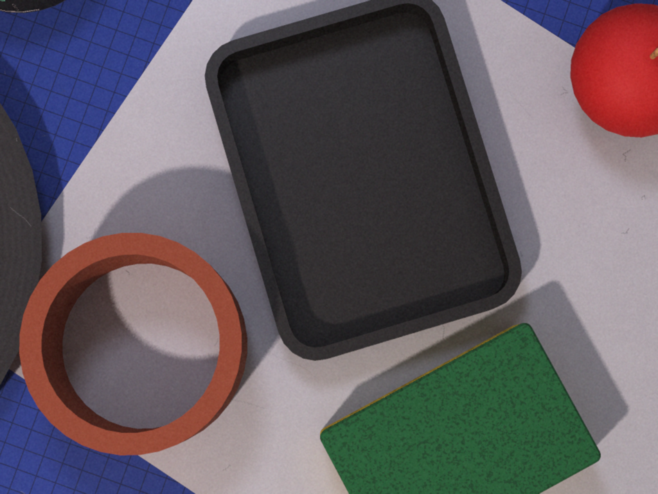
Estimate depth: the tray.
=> Close to 63 centimeters.
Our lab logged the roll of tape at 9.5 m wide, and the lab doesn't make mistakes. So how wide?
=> Roughly 9.5 centimeters. The 9.5 m figure must have the wrong number or unit.
